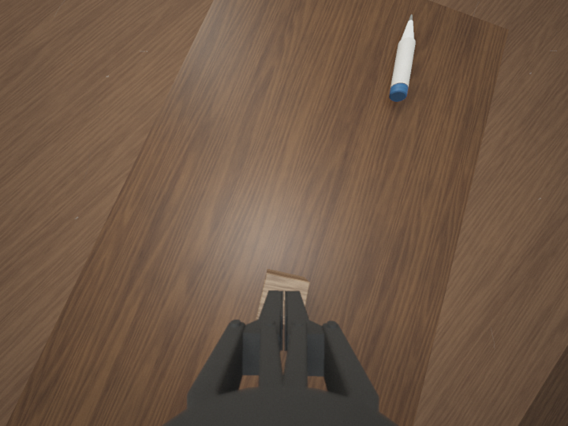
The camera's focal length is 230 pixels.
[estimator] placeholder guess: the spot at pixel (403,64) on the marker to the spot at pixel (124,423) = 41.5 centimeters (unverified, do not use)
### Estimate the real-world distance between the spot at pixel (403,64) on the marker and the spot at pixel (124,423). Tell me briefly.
Straight line: 42.5 centimeters.

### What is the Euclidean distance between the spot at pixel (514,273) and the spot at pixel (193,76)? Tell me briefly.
roughly 38.6 centimeters

